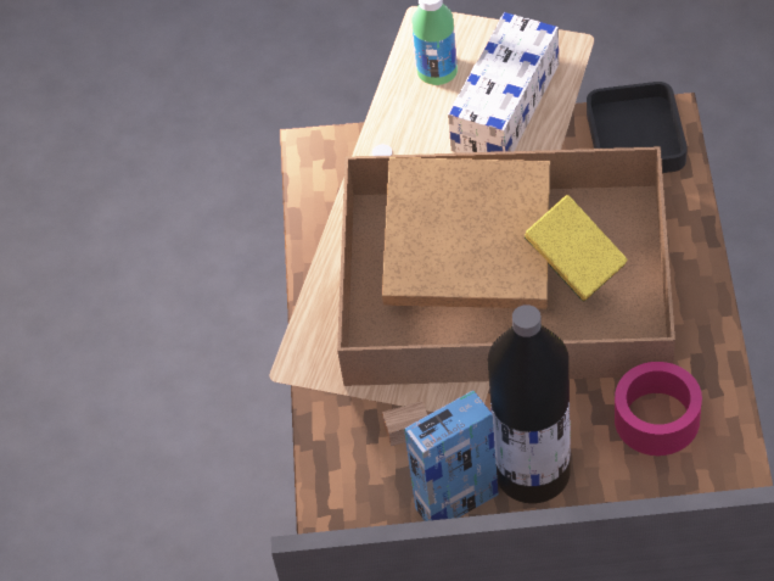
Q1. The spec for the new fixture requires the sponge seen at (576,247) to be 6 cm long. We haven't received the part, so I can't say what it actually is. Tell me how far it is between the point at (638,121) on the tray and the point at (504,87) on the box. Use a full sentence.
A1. The distance from the point at (638,121) on the tray to the point at (504,87) on the box is 19 cm.

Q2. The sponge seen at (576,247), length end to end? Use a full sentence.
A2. The true length of the sponge seen at (576,247), not its pixel size, is 11 cm.

